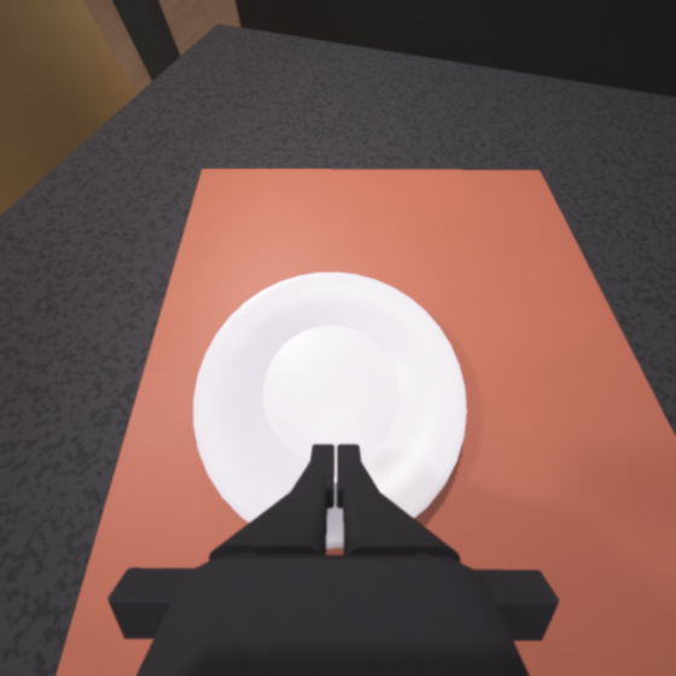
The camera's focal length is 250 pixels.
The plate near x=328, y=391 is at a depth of 5.6 in.
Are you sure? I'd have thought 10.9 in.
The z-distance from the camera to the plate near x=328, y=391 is 5.6 in.
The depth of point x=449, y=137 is 9.7 in.
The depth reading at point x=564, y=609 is 4.3 in.
